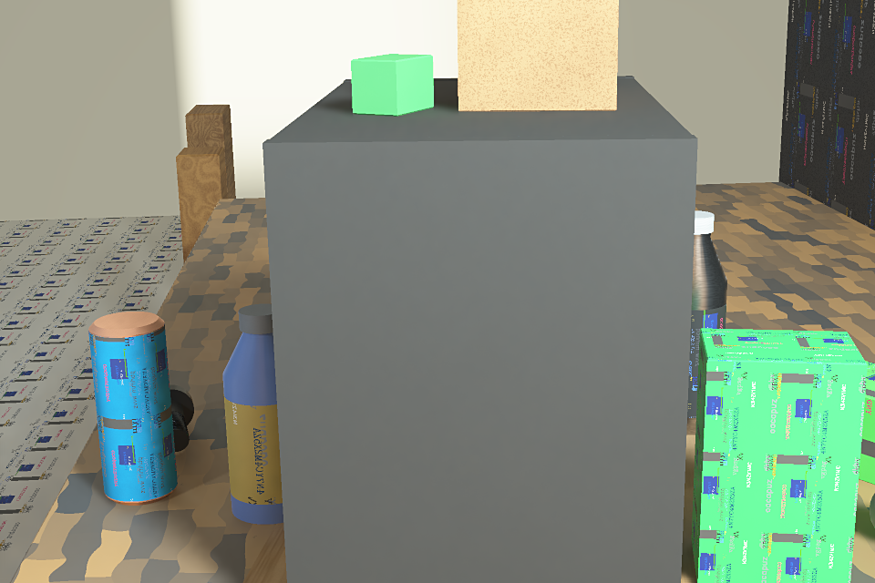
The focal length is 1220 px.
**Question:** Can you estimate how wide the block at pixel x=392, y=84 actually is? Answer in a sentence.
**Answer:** Width-wise, the block at pixel x=392, y=84 comes in at 3.7 centimetres.

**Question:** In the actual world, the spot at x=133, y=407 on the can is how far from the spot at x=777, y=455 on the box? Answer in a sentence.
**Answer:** Going straight from the spot at x=133, y=407 on the can to the spot at x=777, y=455 on the box covers 43.9 centimetres.

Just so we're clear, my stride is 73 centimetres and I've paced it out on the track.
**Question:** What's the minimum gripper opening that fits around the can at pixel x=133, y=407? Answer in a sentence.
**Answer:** The width across the can at pixel x=133, y=407 works out to 5.2 centimetres.

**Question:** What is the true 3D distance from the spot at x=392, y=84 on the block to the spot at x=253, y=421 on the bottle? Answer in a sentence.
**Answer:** Taking depth into account, the spot at x=392, y=84 on the block and the spot at x=253, y=421 on the bottle are 25.6 centimetres apart.

